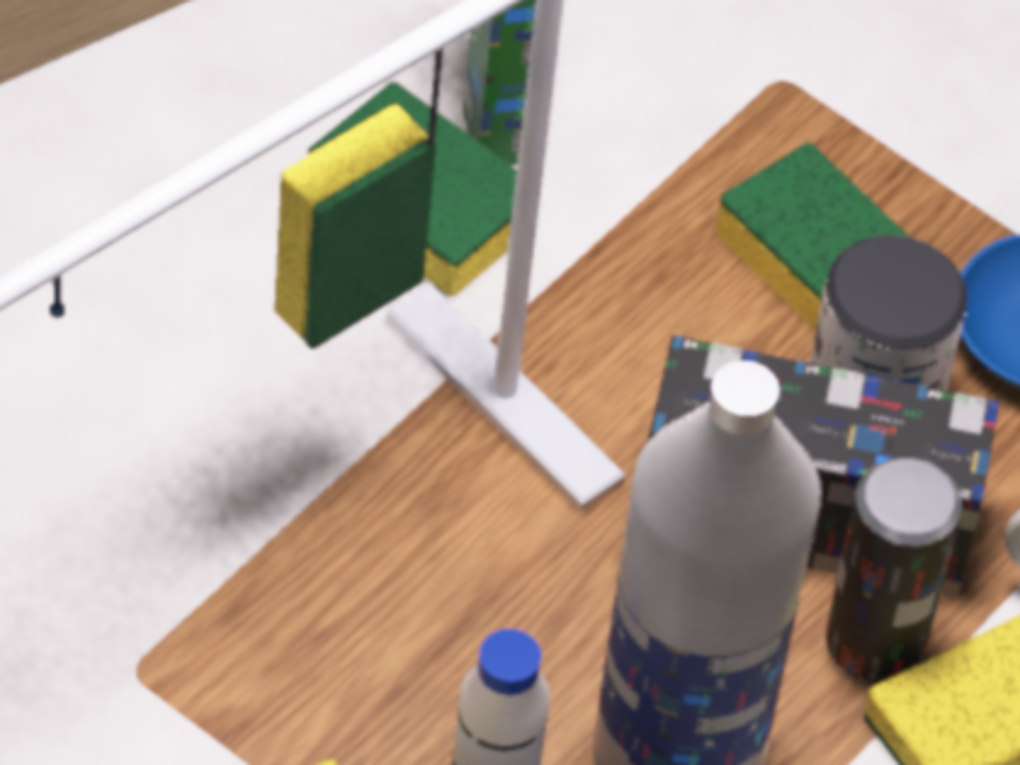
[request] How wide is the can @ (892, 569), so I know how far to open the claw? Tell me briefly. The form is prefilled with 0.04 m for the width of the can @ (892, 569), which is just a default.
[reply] For the can @ (892, 569), the width is 0.05 m.
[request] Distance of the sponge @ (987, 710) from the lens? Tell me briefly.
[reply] The camera is separated from the sponge @ (987, 710) by 2.46 m.
